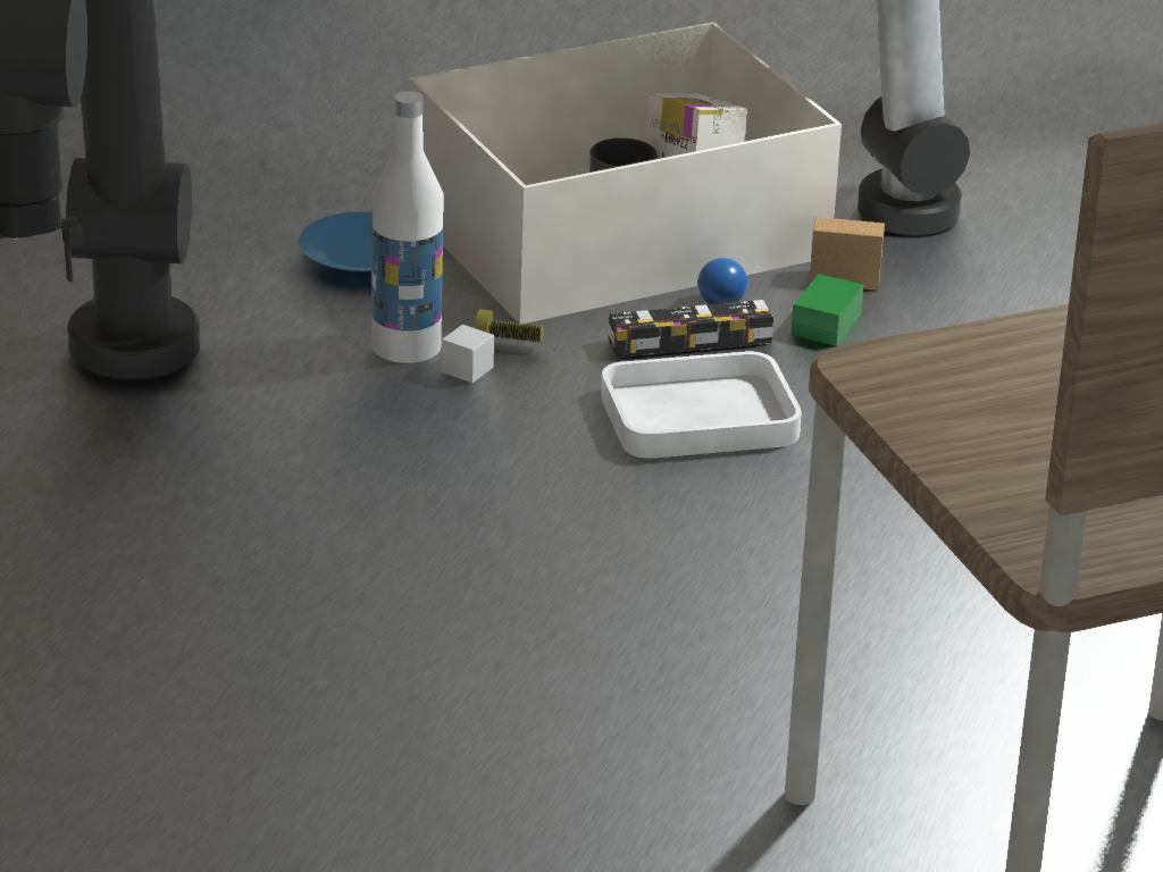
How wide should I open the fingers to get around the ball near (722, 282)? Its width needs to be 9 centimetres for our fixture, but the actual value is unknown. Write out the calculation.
Distance: about 396.9 cm
Endpoints: (697, 281), (747, 281)
Size in the image = 747 - 697 = 50 px
Focal length: about 3560 px
Physical size = distance * size in the image / focal length = 396.9 * 50 / 3560 = 5.6 cm
